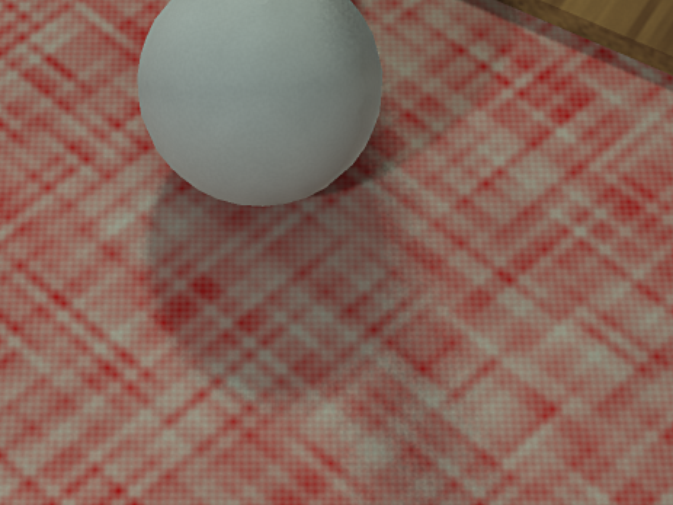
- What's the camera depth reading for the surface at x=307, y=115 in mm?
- 526 mm.
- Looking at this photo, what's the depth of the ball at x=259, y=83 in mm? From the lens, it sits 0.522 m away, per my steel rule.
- 522 mm.
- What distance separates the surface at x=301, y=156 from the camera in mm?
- 531 mm.
